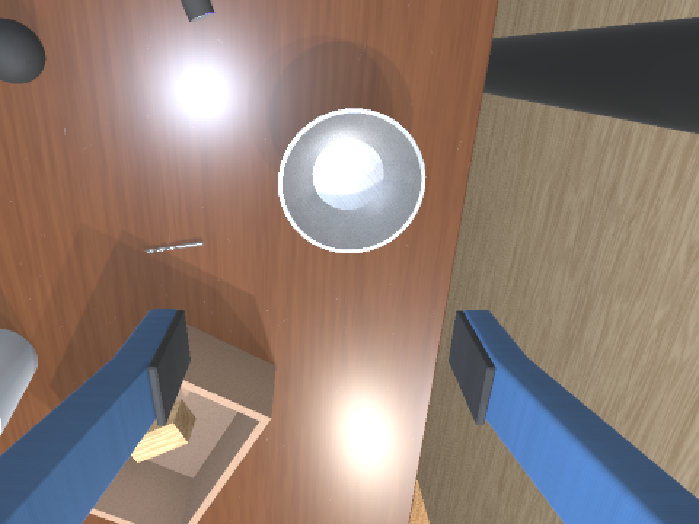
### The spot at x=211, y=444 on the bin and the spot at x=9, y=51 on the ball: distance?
approximately 37.8 cm

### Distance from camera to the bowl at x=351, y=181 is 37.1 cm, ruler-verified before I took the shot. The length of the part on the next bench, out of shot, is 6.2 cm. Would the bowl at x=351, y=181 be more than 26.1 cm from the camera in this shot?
yes

